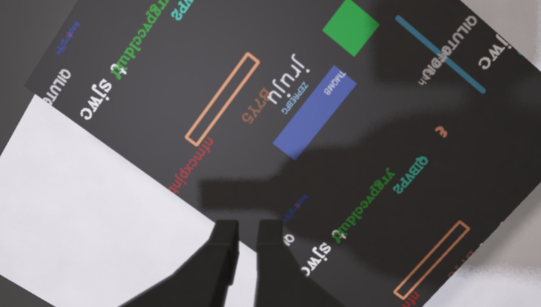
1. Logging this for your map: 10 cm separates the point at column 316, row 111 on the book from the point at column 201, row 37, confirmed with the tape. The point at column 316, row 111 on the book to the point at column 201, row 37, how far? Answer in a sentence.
It's 10 cm, as stated.
